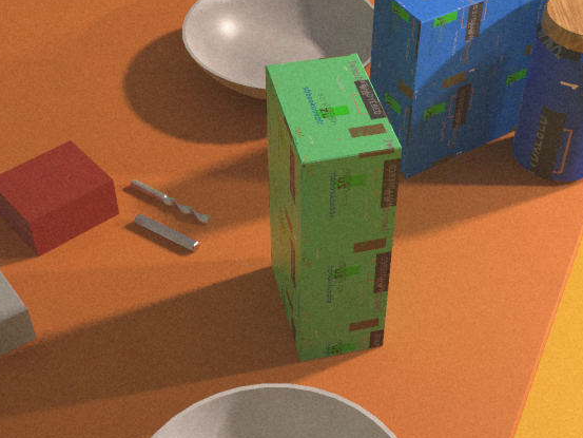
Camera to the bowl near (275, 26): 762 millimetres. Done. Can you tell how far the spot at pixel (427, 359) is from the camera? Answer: 545 millimetres
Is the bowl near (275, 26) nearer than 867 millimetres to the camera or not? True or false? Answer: True
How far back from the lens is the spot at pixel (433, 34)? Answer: 576 millimetres
